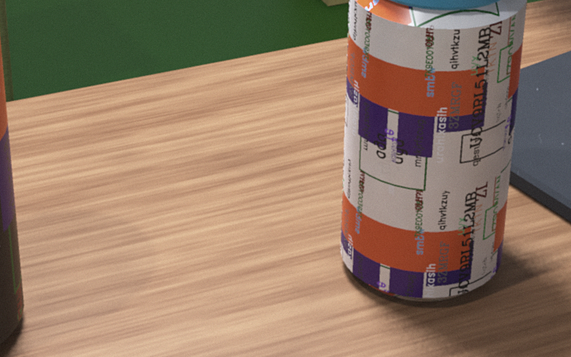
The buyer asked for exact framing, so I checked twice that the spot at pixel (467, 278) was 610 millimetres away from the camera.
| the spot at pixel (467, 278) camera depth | 610 millimetres |
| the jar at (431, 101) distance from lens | 564 millimetres |
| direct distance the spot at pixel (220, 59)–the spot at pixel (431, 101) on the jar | 2150 millimetres |
